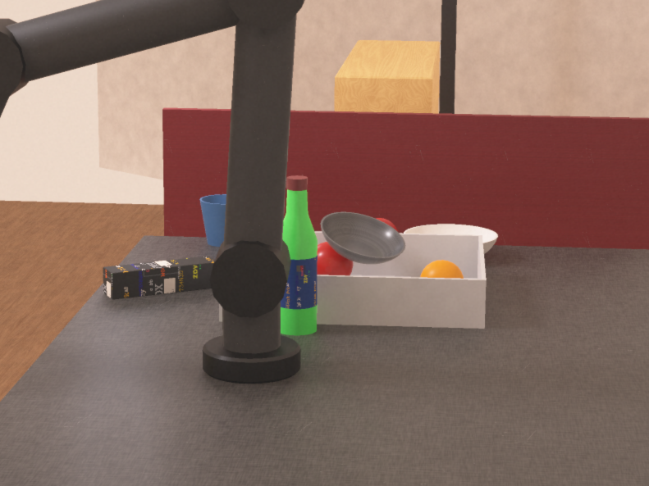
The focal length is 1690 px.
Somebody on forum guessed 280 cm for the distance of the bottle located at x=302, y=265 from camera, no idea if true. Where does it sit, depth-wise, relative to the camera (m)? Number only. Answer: 2.46
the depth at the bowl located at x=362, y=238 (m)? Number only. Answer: 2.75
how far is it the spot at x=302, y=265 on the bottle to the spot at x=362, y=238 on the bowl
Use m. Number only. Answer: 0.31
